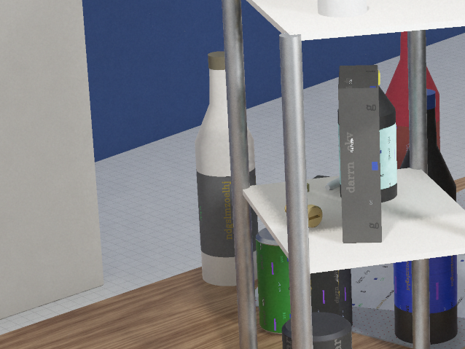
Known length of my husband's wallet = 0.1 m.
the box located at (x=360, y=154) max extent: 0.2 m
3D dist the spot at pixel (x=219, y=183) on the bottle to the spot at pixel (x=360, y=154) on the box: 0.6 m
